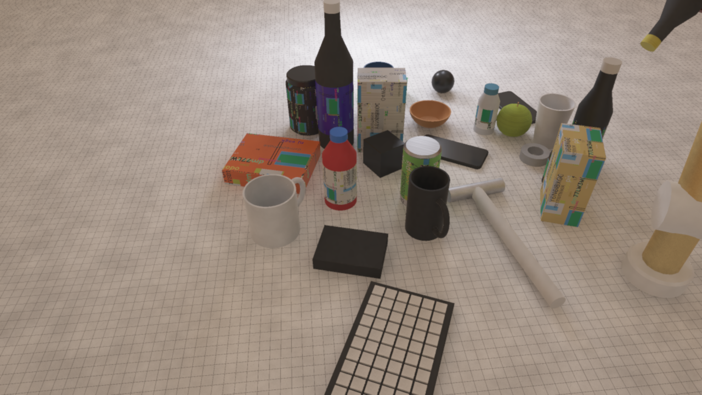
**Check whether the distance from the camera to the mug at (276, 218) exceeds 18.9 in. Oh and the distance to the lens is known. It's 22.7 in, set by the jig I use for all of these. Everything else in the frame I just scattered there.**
Yes.

